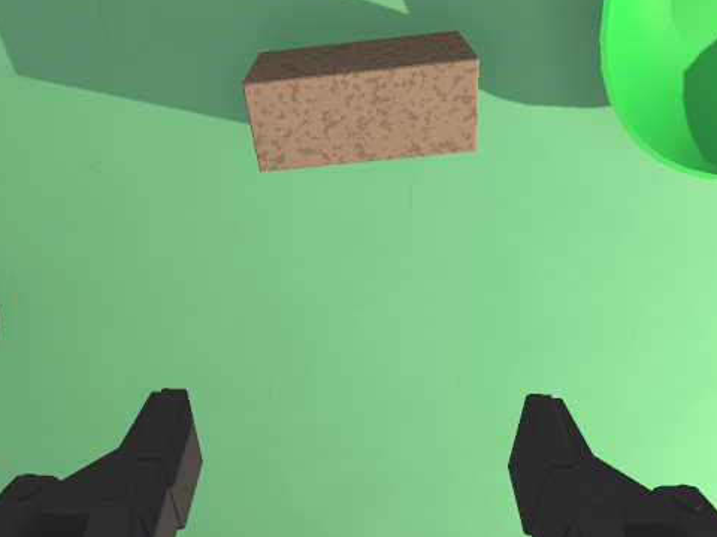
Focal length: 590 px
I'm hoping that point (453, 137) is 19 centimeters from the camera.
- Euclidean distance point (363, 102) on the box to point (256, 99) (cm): 5
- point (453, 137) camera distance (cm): 28.4
